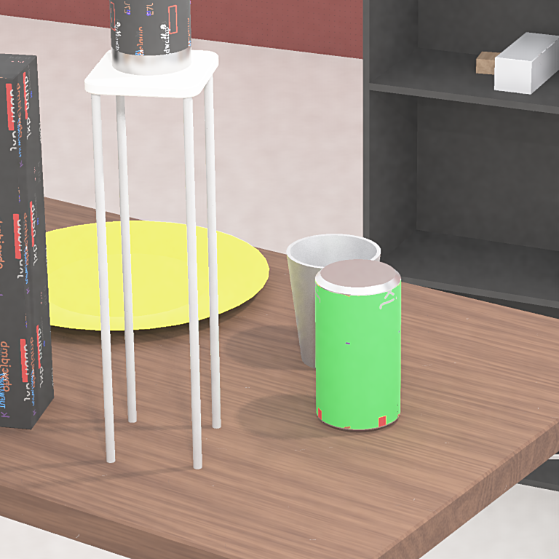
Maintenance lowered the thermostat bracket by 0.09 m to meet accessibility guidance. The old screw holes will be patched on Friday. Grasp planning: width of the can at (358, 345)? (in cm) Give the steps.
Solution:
Distance from the camera ~ 199.3 cm
Edges: (316, 345), (400, 345)
Apparent size = 400 - 316 = 84 px
Focal length ~ 2580 px
Actual size = distance from the camera * apparent size / focal length = 199.3 * 84 / 2580 = 6.5 cm
